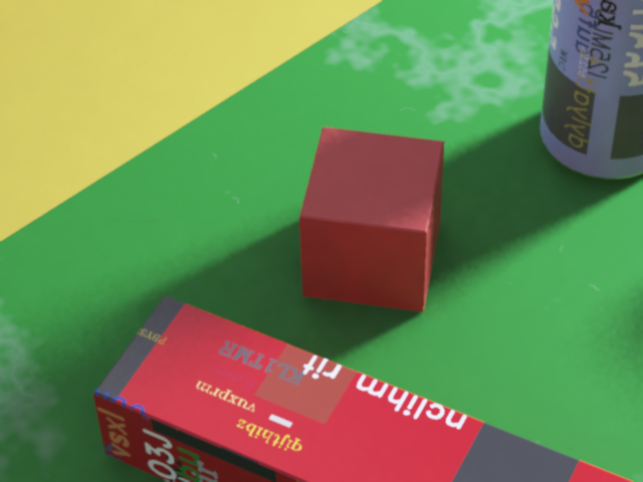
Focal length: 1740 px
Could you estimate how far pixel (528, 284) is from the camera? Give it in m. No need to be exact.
The depth is 0.66 m.

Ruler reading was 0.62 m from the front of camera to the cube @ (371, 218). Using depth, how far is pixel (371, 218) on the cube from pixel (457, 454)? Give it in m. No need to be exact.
Straight line: 0.1 m.

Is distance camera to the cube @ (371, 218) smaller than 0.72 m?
Yep

